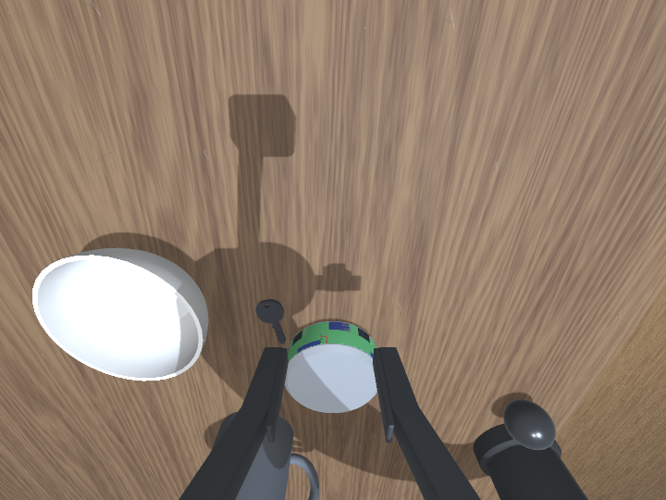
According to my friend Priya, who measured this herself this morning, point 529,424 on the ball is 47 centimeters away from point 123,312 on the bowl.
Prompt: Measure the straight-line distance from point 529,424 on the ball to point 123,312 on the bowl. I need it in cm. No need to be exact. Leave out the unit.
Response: 47

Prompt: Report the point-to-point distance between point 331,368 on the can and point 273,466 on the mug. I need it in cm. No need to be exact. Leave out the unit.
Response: 17

